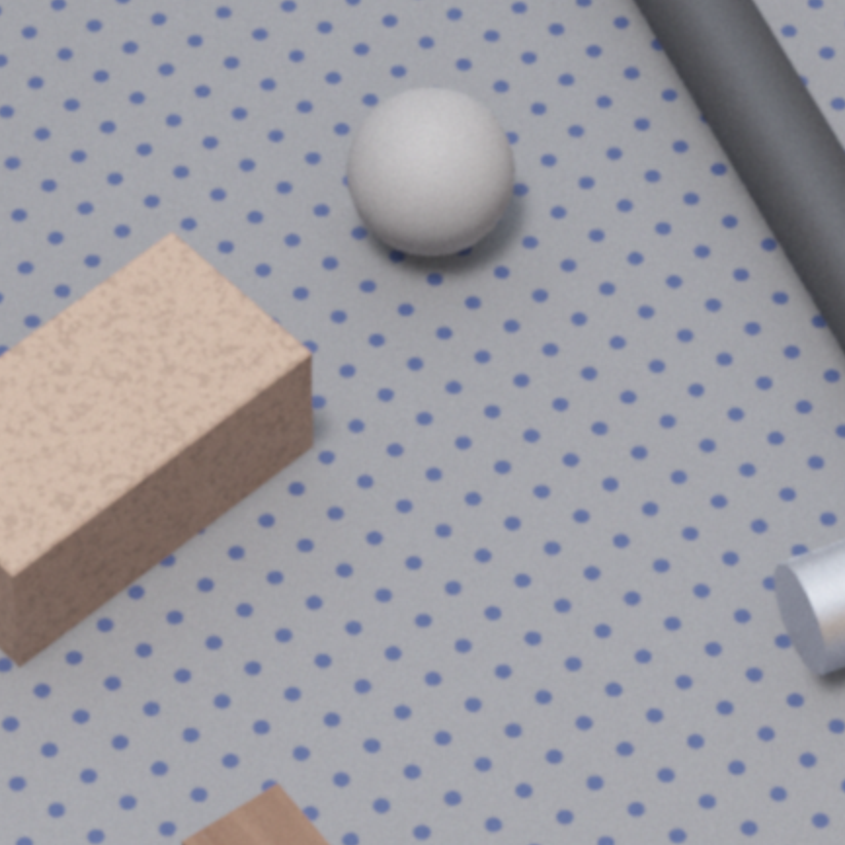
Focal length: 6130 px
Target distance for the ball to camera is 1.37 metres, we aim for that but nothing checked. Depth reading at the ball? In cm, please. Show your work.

Real size ≈ 3.9 cm
Edge pixels: (348, 171), (514, 171)
Size in the image = 514 - 348 = 166 px
Distance from the camera = focal length × real size / size in the image = 6130 × 3.9 / 166 = 144.0 cm
